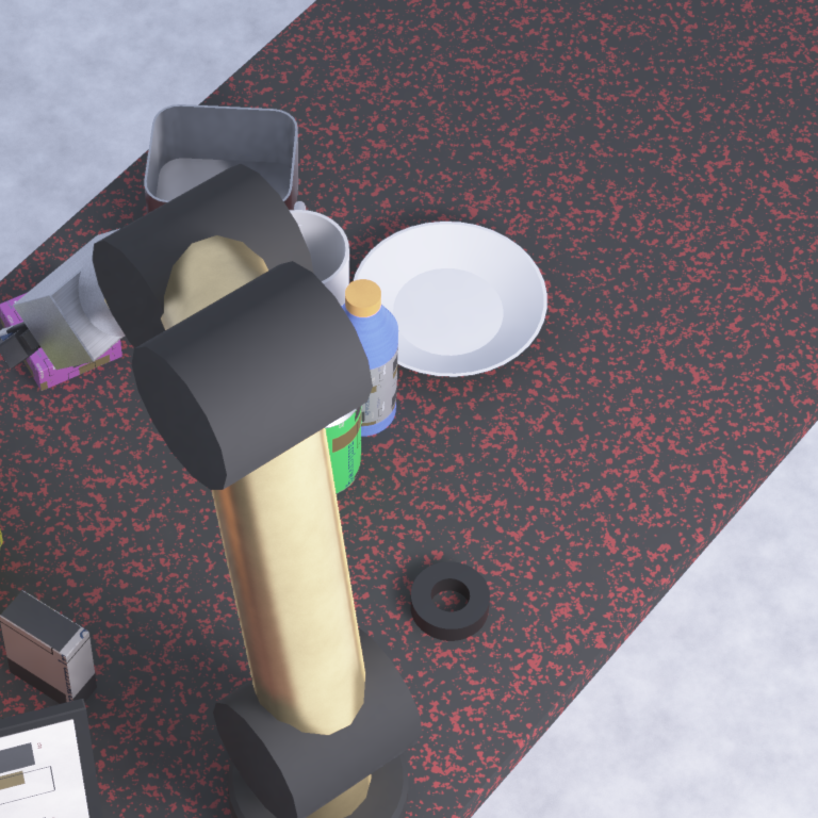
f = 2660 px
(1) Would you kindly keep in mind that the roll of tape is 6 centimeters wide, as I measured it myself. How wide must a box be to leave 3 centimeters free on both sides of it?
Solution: 12 centimeters
